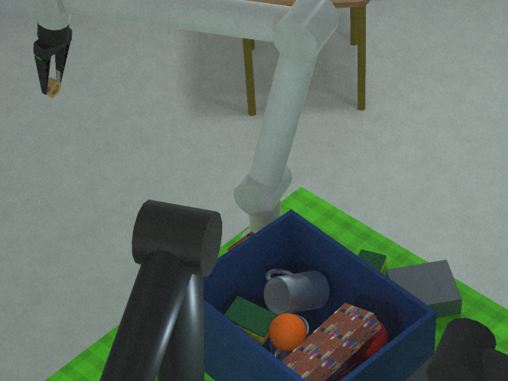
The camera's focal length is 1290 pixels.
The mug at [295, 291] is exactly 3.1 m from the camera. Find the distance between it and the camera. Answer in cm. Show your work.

Depth = 310.0 cm (from the question)
No estimate is needed, so the answer is 310.0 cm.
